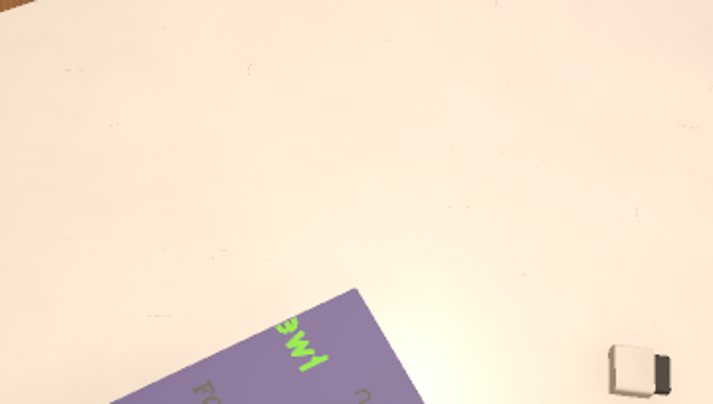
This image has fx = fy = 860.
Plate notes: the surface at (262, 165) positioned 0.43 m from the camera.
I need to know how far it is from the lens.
0.43 m
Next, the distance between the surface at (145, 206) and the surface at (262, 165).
0.062 m
